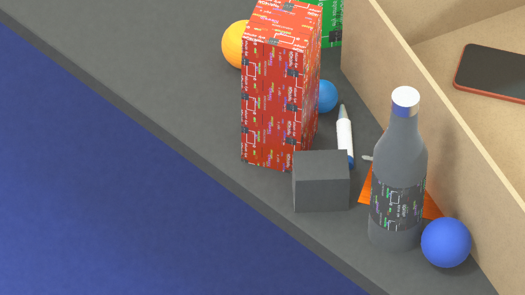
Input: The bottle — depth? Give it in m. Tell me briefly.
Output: Roughly 2.41 m from the viewpoint.
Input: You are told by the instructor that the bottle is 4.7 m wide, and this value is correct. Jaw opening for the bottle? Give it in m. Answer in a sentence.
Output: Roughly 0.06 m. The 4.7 m figure must have the wrong number or unit.
